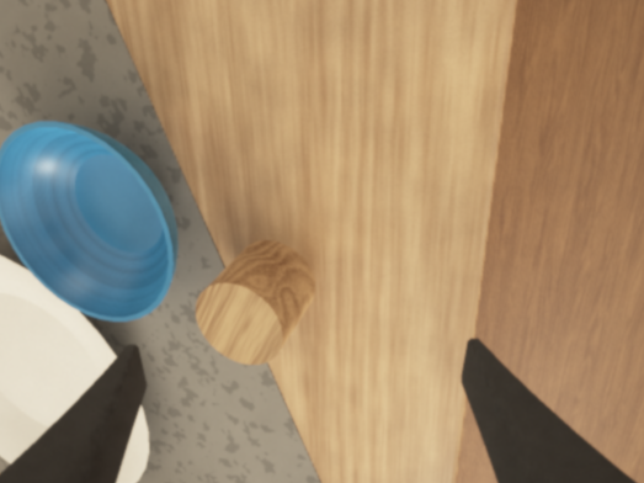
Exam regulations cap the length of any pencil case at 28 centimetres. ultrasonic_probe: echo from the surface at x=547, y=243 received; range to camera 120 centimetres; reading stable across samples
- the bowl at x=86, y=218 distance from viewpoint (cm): 42
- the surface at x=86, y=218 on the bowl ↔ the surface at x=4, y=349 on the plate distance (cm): 23
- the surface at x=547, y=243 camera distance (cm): 120
